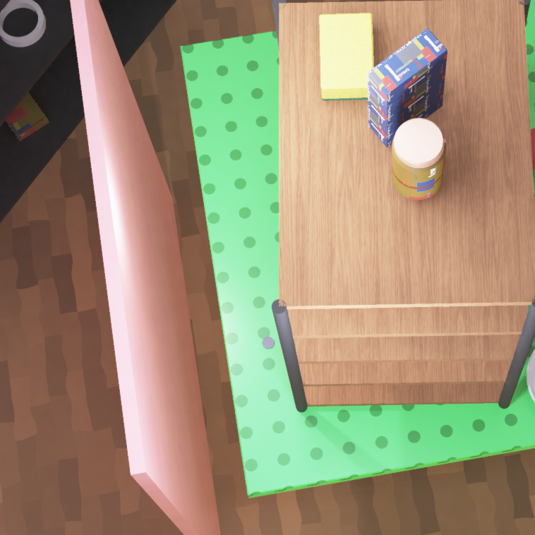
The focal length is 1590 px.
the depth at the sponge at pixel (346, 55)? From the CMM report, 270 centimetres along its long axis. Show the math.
270 centimetres can't be right, so I'll go by the picture.
Real size ~ 11.1 cm
Opposite edges: (345, 13), (348, 99)
Size in the image = sqrt((348 - 345)**2 + (99 - 13)**2) = 86 px
Depth = focal length * real size / size in the image = 1590 * 11.1 / 86 = 205.2 cm
